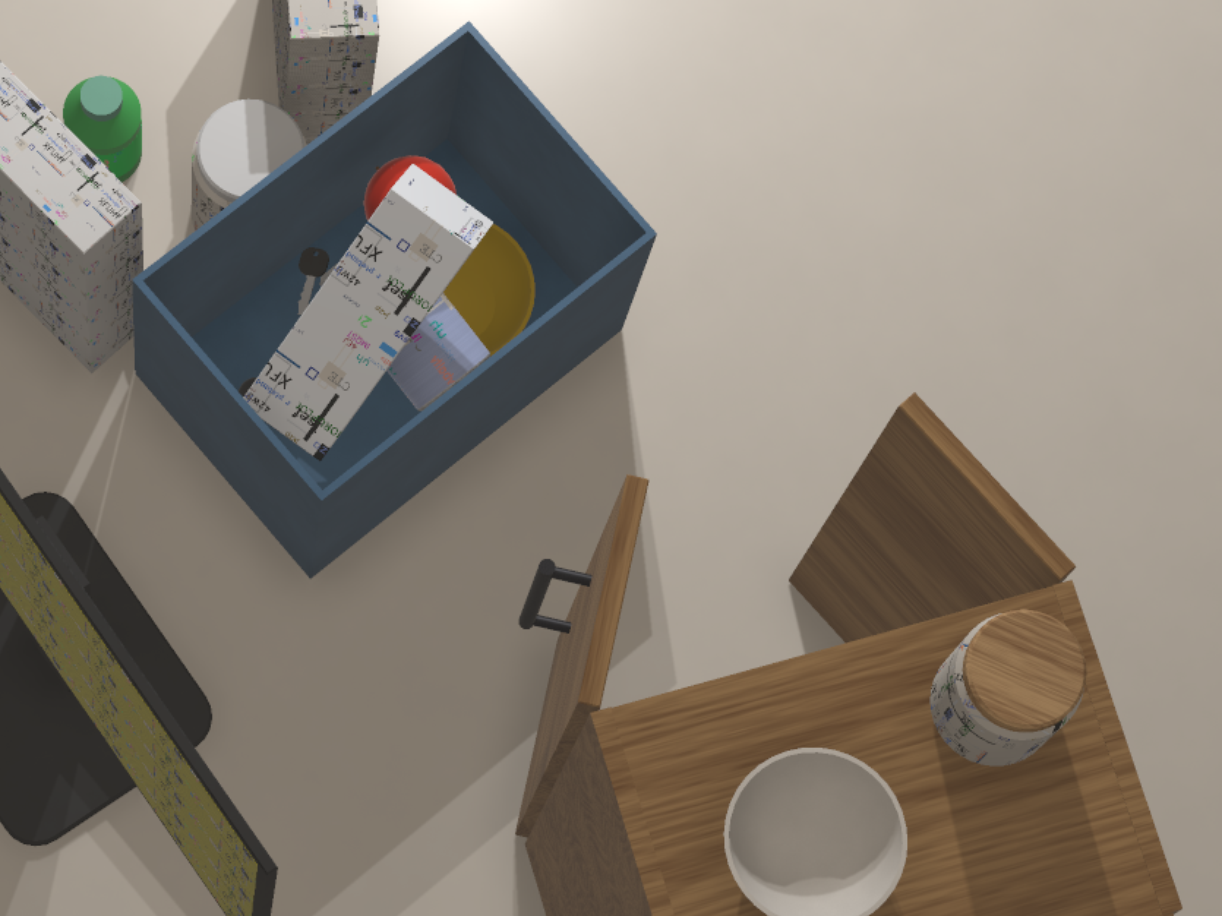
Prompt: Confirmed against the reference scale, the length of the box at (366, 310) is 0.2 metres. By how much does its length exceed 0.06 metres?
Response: 0.14 metres.

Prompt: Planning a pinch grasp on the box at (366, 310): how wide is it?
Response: 0.07 metres.

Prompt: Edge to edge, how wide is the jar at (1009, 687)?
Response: 0.08 metres.

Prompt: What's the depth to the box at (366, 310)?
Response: 2.62 metres.

